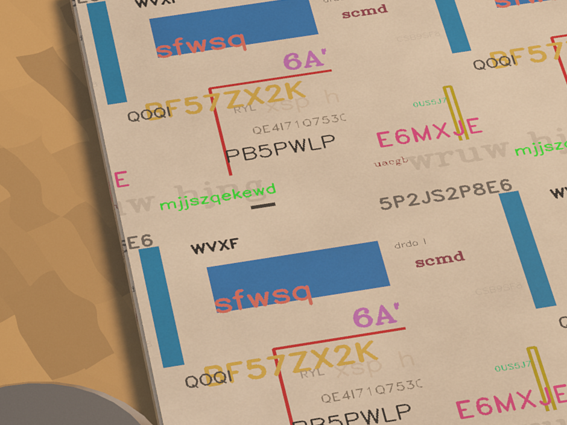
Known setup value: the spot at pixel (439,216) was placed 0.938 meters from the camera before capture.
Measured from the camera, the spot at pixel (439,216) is 0.938 meters away.
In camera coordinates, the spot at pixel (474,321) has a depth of 0.908 meters.
